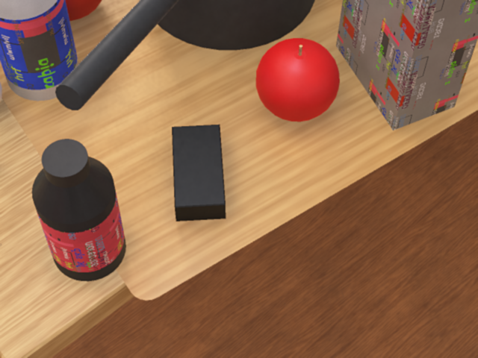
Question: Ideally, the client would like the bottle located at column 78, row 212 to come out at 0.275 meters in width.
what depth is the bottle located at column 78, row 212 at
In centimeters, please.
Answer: 60.6 cm

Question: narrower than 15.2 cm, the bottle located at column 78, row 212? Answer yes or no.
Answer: Yes

